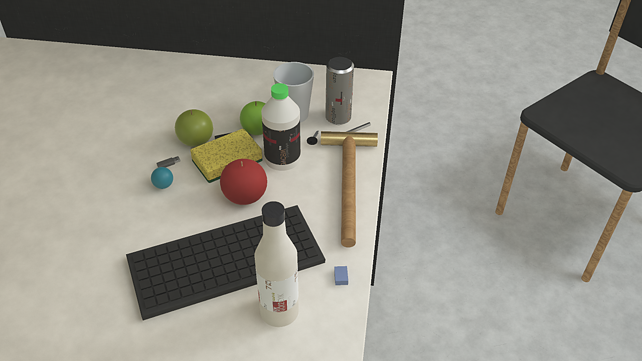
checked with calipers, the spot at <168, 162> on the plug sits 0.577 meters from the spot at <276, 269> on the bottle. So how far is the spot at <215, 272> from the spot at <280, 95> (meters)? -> Around 0.425 meters.
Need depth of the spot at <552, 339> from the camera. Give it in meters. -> Around 2.706 meters.
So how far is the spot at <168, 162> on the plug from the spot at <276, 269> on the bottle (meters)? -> 0.577 meters.
